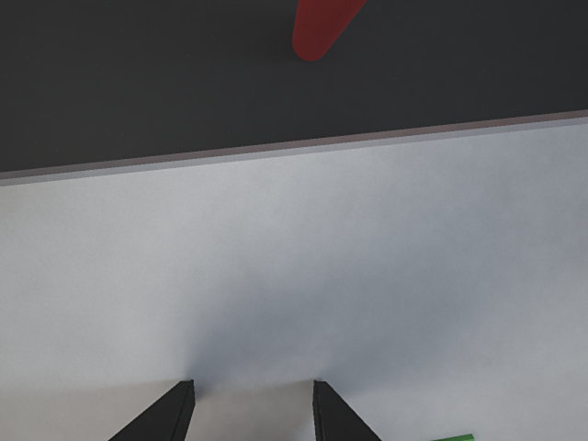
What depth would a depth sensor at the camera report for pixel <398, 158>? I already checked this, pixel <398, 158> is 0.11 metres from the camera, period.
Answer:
0.11 metres
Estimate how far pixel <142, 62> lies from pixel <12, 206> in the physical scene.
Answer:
approx. 0.84 metres
